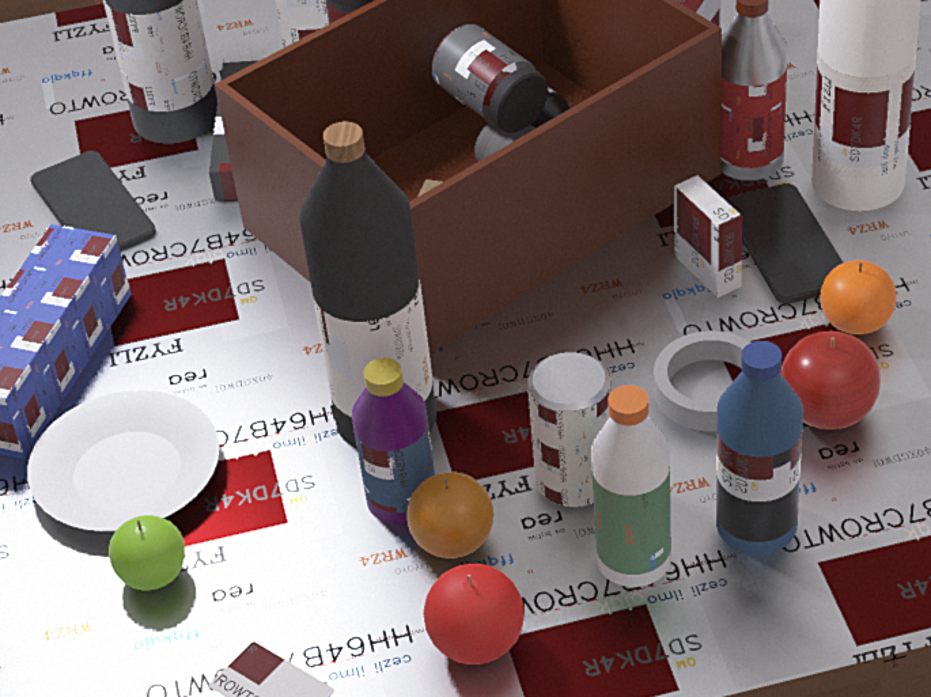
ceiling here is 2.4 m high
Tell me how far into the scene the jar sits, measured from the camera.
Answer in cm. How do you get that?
Actual size ≈ 6.4 cm
Edge pixels: (469, 106), (510, 51)
Size in pixels = √((510 − 469)² + (106 − 51)²) = 69 px
Focal length ≈ 2130 px
Distance = focal length × actual size / size in pixels = 2130 × 6.4 / 69 = 197.6 cm
